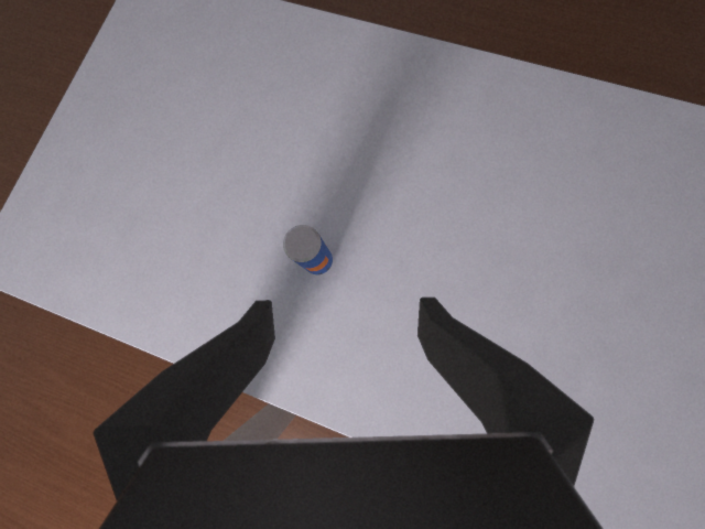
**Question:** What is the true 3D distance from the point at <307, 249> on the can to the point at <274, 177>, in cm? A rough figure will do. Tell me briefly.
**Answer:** Roughly 24 cm.

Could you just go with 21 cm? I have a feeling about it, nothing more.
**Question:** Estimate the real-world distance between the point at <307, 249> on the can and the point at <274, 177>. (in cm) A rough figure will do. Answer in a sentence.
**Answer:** That's roughly 24 cm.

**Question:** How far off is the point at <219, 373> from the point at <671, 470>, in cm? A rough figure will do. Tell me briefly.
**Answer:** roughly 69 cm

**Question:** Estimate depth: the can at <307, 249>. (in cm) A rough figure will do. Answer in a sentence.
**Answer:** That's 43 cm.

